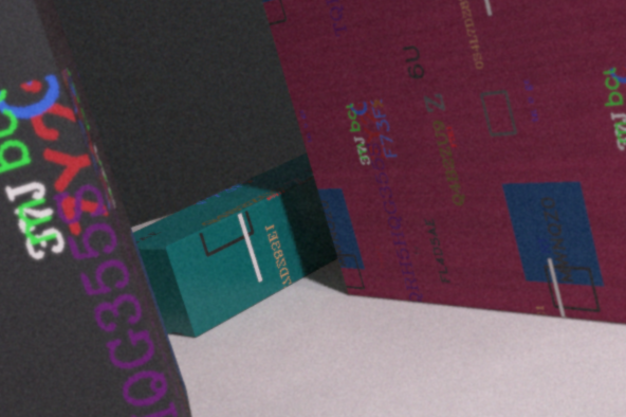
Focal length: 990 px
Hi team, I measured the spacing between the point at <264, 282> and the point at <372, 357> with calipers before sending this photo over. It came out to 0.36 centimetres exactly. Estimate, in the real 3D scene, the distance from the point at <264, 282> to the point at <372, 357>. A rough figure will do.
0.36 centimetres can't be right. It looks like about 10 centimetres.
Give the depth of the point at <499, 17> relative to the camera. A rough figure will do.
About 27 centimetres
